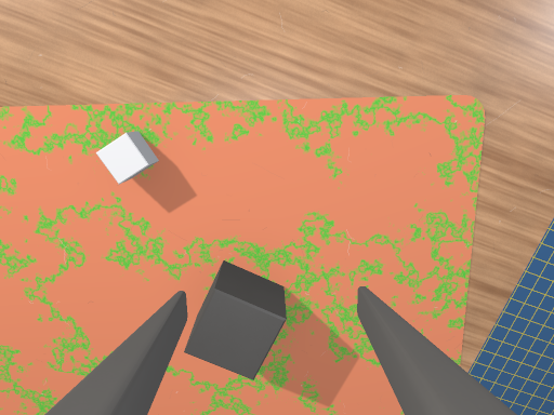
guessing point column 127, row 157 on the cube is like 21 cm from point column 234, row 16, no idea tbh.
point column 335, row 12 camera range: 24 cm
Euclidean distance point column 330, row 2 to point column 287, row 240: 16 cm
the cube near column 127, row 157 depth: 24 cm
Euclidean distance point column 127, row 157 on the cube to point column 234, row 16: 11 cm
